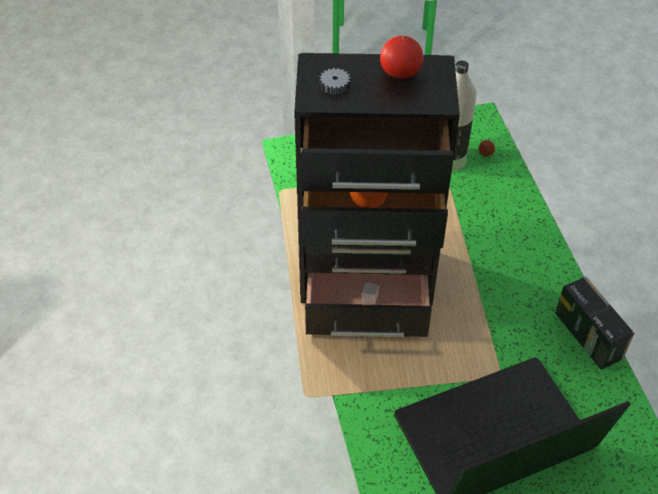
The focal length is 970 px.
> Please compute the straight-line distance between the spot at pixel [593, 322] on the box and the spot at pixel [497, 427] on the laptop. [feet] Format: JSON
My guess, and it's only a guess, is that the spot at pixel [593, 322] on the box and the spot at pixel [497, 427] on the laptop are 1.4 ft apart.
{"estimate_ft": 1}
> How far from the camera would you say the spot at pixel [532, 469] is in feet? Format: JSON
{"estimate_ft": 6.3}
